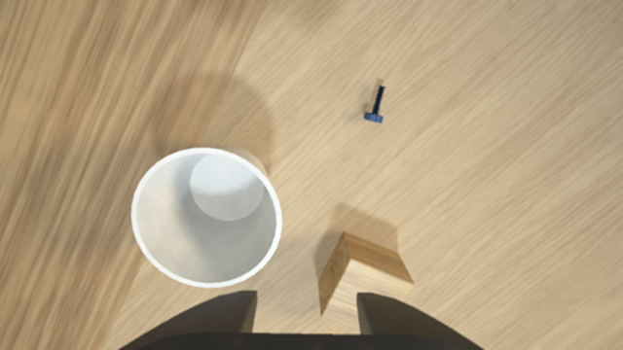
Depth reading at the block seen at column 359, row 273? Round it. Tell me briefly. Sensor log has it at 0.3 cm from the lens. I think there's been a mix-up: it looks like 0.3 m, not 0.3 cm.
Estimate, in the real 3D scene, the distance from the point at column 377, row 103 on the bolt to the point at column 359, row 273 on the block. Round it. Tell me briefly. roughly 0.13 m
